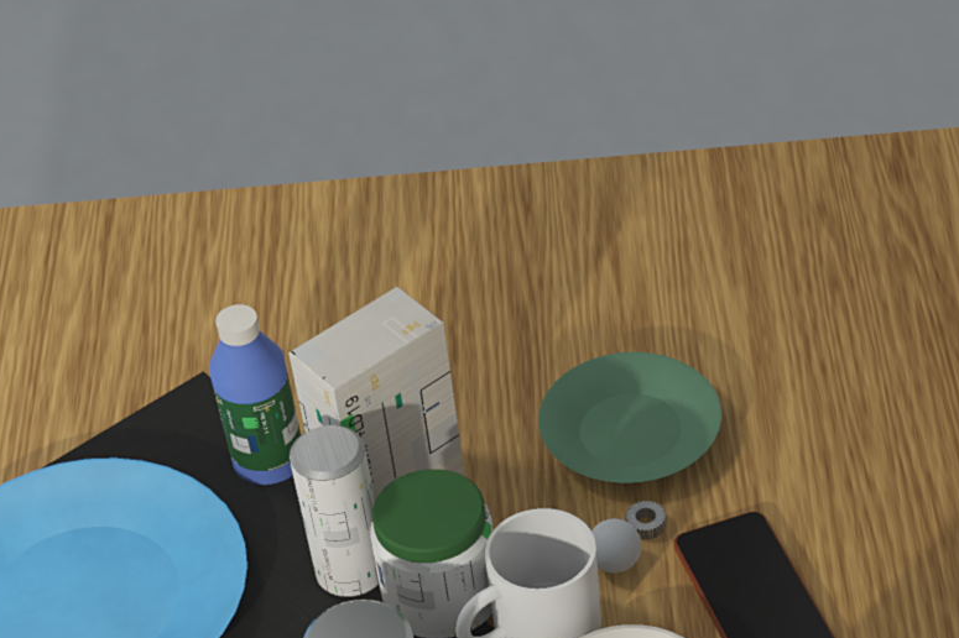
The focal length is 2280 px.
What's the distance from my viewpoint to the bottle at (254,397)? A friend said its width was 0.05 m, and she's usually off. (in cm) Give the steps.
Physical span ≈ 5.6 cm
Endpoints: (217, 403), (290, 386)
Span in the image = sqrt((290 - 217)^2 + (403 - 386)^2) = 75 px
Depth = focal length * physical span / span in the image = 2280 * 5.6 / 75 = 170.2 cm
